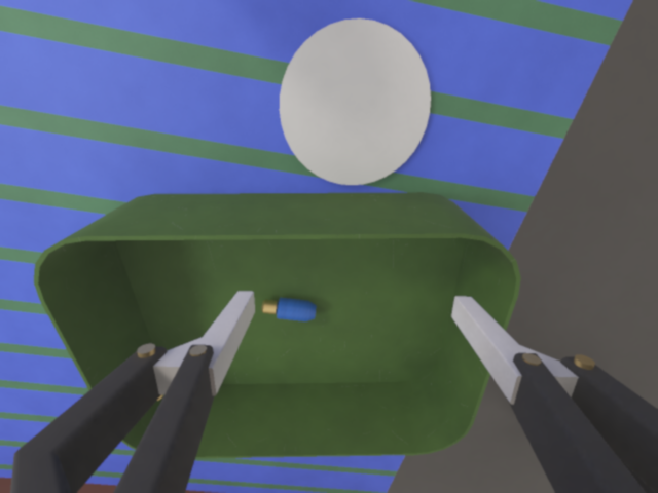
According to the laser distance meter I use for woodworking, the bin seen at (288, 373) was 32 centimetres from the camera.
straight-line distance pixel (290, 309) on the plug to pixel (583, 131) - 133 centimetres
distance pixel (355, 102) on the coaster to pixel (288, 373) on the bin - 27 centimetres
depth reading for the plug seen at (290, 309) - 26 centimetres
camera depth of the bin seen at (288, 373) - 32 centimetres
